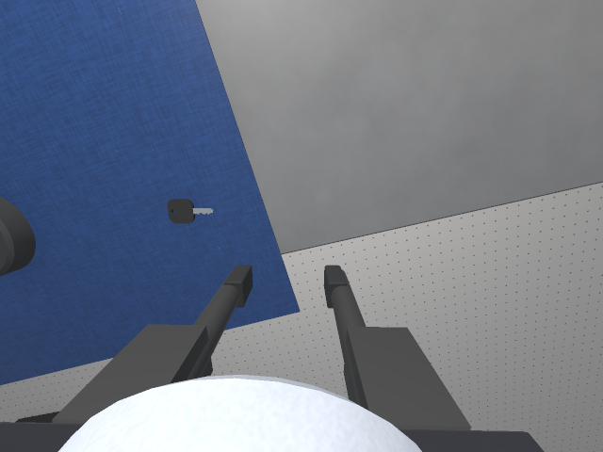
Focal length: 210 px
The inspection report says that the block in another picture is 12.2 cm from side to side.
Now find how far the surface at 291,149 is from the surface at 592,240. 152.3 cm
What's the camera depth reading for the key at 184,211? 20.9 cm
